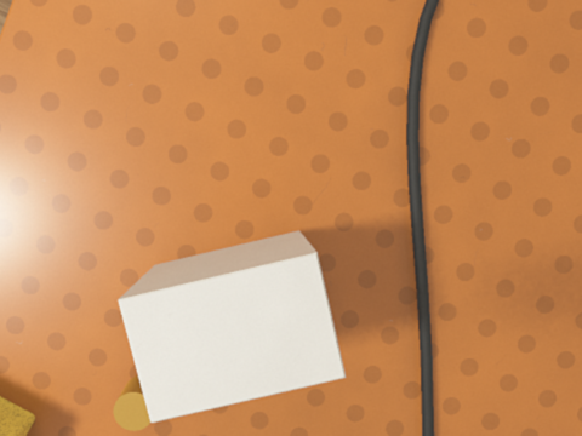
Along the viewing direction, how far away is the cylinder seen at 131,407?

271 mm

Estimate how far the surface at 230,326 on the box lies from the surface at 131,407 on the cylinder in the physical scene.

103 mm

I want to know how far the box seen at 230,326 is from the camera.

212 mm

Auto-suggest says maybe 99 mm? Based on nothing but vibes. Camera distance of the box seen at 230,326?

212 mm

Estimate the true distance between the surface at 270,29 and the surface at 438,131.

110 mm

